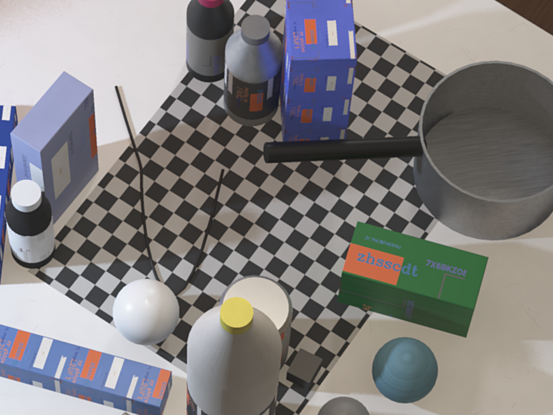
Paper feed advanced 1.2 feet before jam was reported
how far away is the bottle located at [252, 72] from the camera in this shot Approx. 7.7 feet.
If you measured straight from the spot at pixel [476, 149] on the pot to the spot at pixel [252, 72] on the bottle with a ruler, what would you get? Approx. 0.9 feet.
